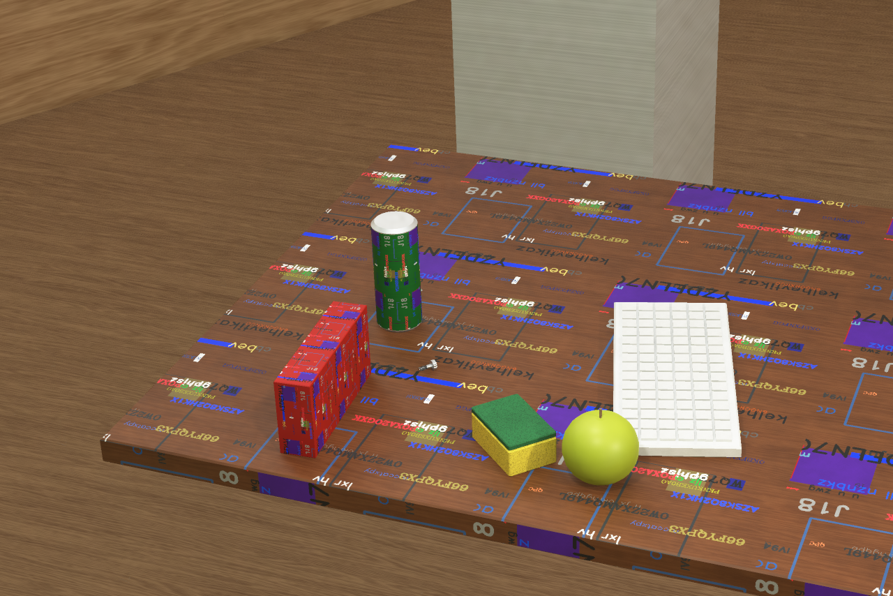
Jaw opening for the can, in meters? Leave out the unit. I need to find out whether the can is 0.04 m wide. 0.05
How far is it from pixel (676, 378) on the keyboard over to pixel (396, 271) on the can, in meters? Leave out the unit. 0.34
